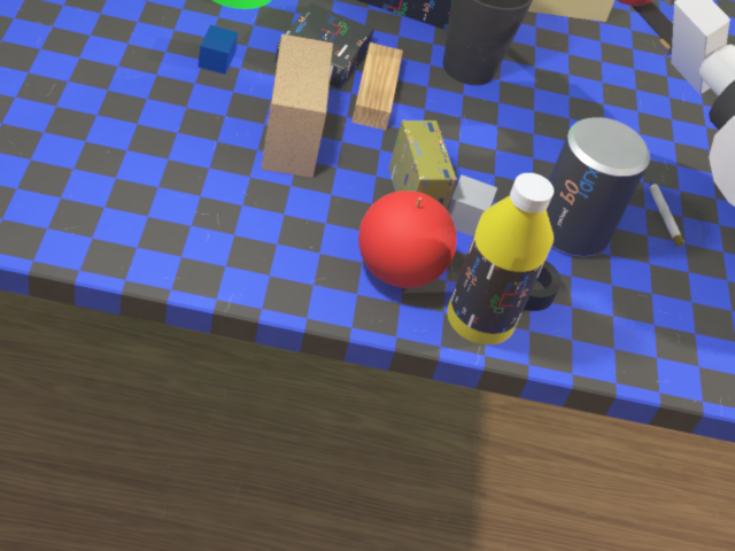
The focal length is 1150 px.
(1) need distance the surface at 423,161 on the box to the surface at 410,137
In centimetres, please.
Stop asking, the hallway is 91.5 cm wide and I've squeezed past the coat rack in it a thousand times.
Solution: 3.2
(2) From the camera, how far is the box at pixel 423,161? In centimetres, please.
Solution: 100.9
